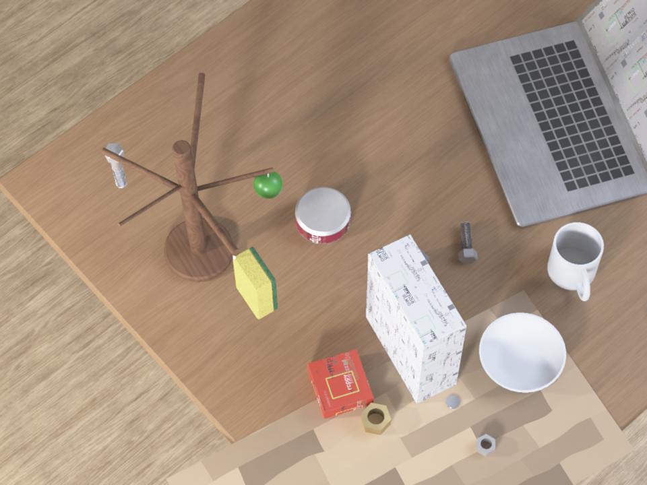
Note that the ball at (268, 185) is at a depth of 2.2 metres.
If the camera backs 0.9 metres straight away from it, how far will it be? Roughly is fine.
3.1 metres.
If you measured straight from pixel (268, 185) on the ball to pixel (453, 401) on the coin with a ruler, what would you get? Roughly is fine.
0.4 metres.
